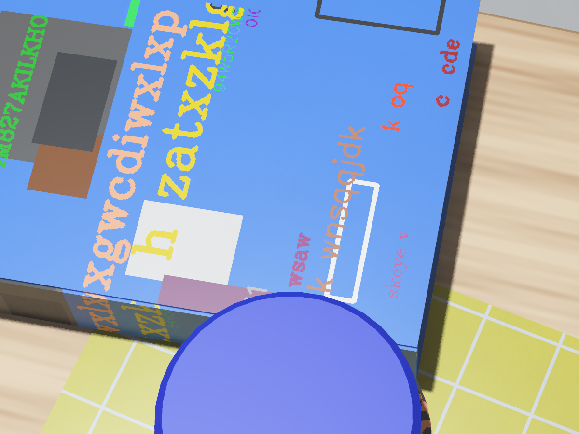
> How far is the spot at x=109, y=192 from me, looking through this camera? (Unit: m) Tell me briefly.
Roughly 0.528 m from the viewpoint.
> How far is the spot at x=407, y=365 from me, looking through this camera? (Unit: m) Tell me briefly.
Estimated at 0.415 m.
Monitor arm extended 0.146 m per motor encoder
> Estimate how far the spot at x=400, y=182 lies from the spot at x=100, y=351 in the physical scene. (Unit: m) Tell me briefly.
Straight line: 0.107 m.
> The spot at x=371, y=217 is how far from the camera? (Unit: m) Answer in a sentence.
The spot at x=371, y=217 sits about 0.519 m away.
